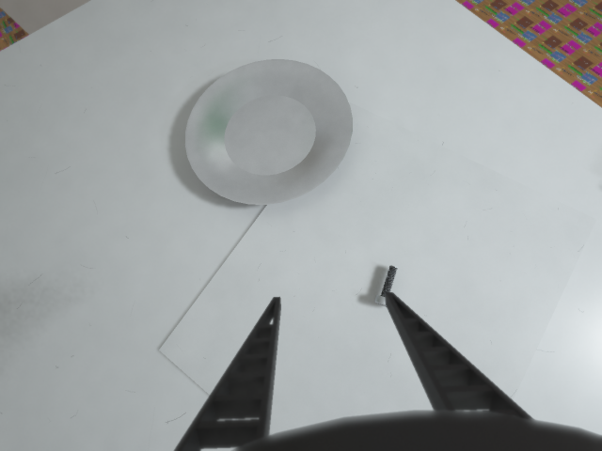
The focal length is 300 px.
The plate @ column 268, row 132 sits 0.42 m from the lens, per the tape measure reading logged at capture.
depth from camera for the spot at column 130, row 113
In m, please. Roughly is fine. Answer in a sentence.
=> The depth of the spot at column 130, row 113 is 0.47 m.
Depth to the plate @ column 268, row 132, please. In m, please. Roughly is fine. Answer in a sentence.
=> The plate @ column 268, row 132 sits 0.42 m from the camera.
